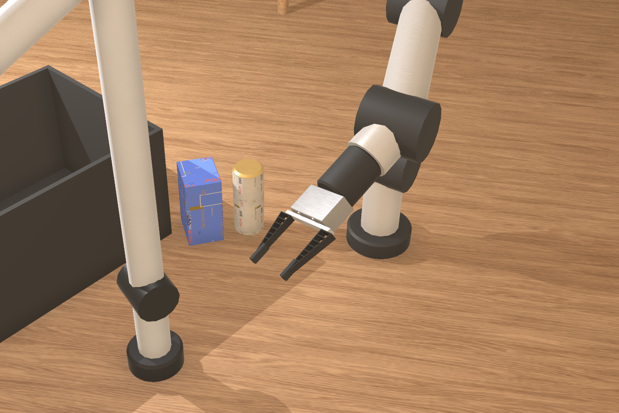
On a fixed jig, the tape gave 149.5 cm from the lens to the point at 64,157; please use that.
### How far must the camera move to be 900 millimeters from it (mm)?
595 millimeters

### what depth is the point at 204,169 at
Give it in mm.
approx. 1329 millimeters

